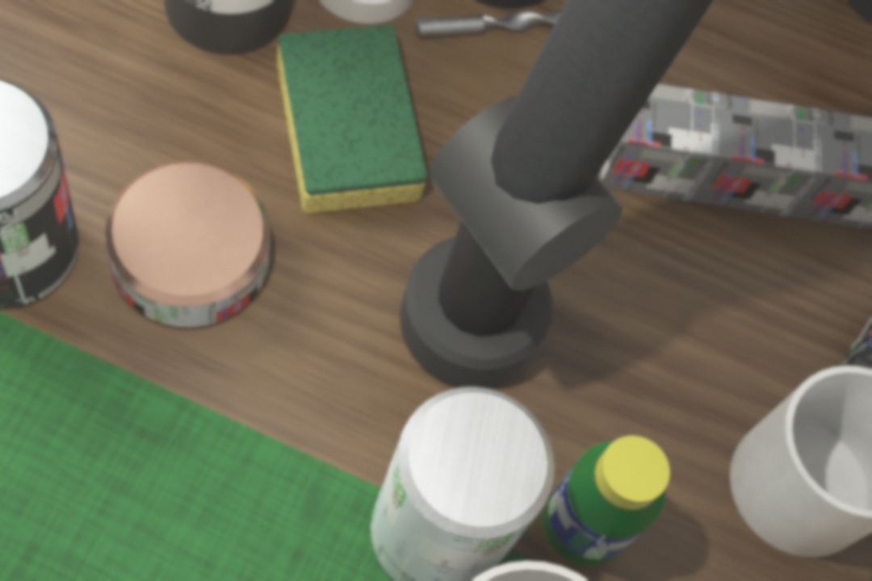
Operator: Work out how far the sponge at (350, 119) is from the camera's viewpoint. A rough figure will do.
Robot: 0.72 m.
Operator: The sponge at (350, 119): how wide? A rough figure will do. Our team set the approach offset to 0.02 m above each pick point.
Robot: 0.07 m.
